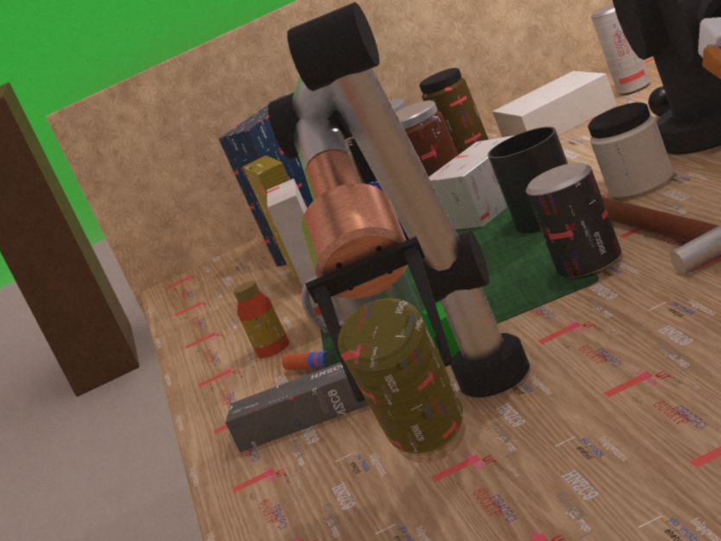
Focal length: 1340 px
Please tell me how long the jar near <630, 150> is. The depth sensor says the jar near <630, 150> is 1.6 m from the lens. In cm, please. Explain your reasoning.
Depth ≈ 160.0 cm (from the question)
Edges: (614, 108), (645, 193)
Apparent span = √((645 − 614)² + (193 − 108)²) = 90 px
Actual span = depth × apparent span ÷ focal length = 160.0 × 90 ÷ 1340 = 10.7 cm
